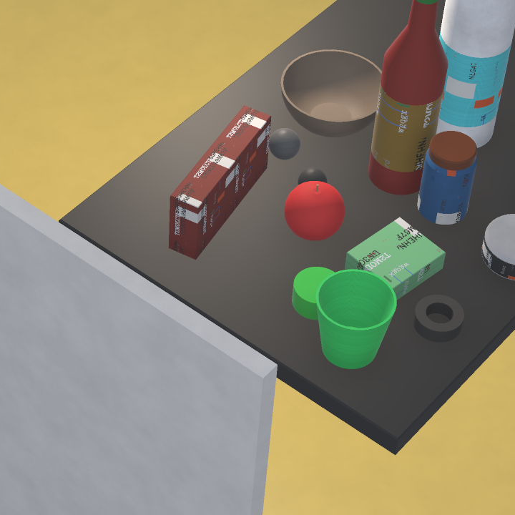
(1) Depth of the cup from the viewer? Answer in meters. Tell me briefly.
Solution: Approximately 2.08 meters.
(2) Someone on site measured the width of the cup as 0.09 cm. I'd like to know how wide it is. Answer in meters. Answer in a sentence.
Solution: About 0.09 meters, going by the photo. Is 0.09 cm a typo?
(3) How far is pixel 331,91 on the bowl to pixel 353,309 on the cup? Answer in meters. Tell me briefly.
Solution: Roughly 0.39 meters.
